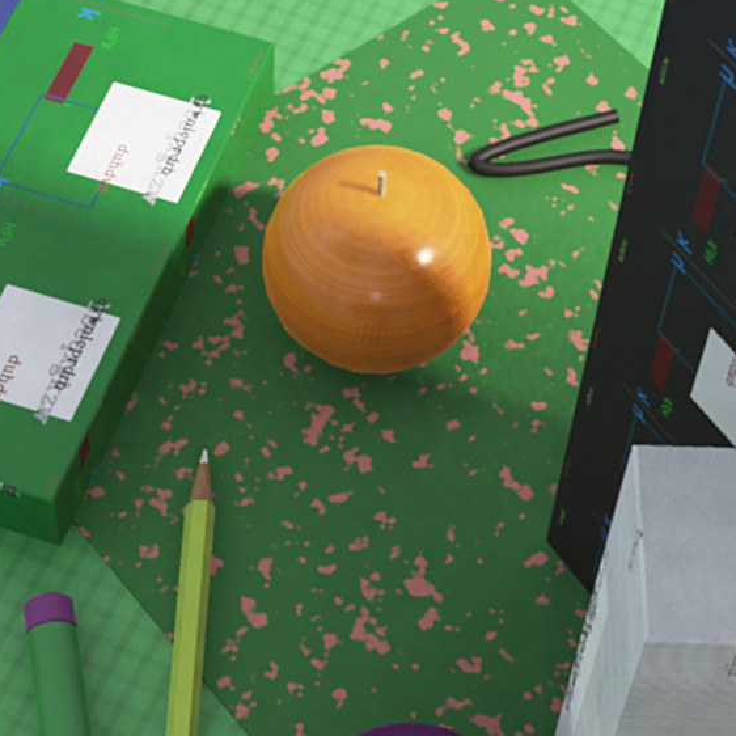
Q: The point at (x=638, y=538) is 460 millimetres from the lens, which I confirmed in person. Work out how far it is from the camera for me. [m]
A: 0.46 m
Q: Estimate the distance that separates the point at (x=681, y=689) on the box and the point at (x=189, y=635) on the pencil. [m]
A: About 0.219 m
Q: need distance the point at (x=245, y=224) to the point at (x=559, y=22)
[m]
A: About 0.15 m
